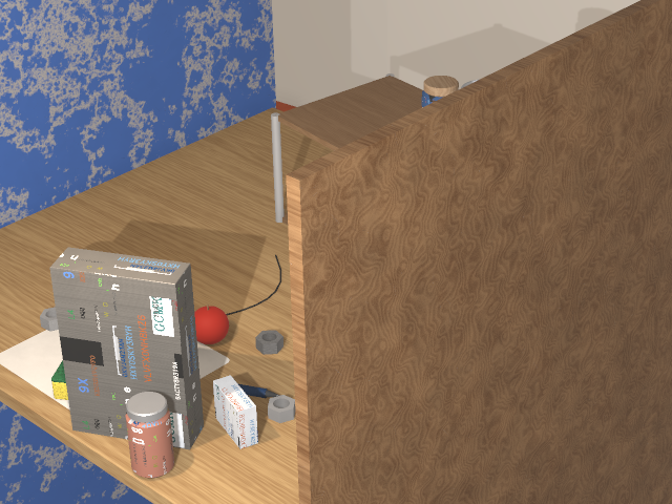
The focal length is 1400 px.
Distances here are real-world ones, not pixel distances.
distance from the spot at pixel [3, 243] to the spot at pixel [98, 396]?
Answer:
2.1 feet
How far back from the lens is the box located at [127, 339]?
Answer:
6.4 feet
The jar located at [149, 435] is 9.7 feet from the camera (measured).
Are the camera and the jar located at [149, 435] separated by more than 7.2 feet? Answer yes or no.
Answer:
yes
